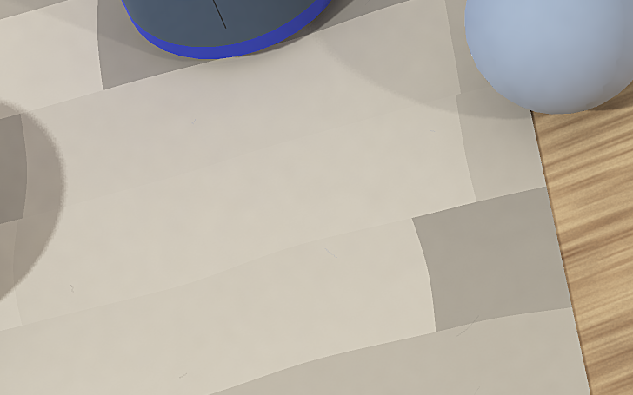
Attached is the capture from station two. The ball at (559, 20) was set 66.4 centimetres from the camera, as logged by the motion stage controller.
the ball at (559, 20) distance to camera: 66.4 centimetres
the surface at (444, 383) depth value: 65.8 centimetres
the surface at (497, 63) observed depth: 67.4 centimetres
